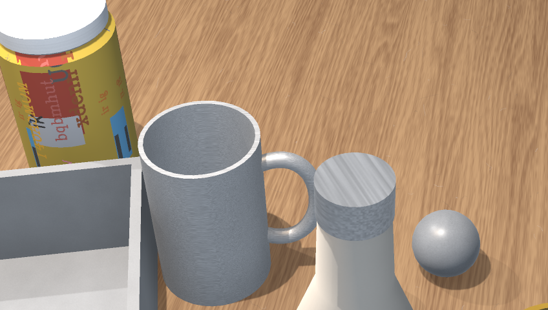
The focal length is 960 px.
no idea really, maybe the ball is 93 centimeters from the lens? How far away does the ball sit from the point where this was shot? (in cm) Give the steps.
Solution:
Real span ~ 4.1 cm
Opposite edges: (412, 243), (479, 243)
Apparent span = 479 - 412 = 67 px
Distance = focal length * real span / apparent span = 960 * 4.1 / 67 = 58.7 cm
